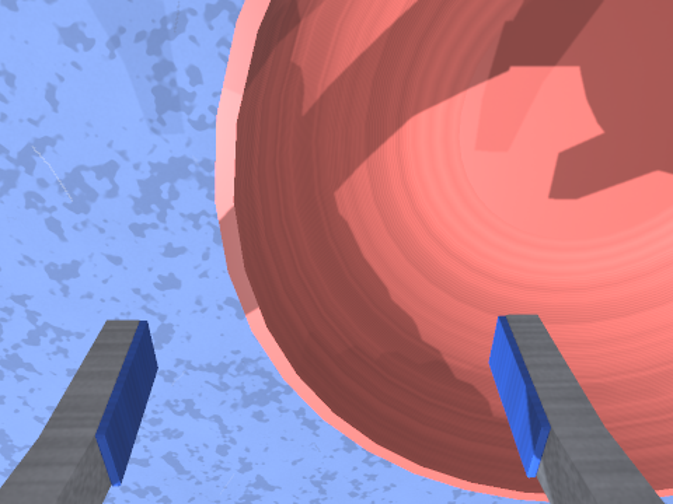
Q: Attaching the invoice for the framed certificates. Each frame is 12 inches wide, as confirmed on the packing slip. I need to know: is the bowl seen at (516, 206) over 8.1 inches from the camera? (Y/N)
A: N
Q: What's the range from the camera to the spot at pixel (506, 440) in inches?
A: 5.8 inches
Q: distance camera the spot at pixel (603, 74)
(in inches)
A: 5 inches
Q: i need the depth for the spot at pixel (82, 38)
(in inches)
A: 5 inches
